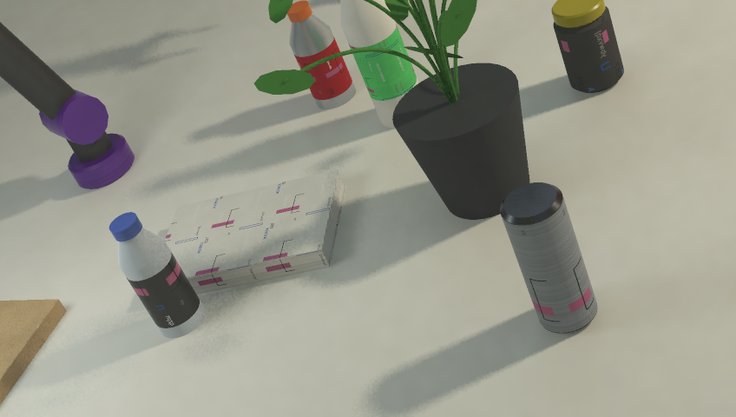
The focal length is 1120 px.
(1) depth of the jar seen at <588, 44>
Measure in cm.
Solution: 121 cm
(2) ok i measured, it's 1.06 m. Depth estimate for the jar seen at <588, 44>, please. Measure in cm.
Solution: 106 cm
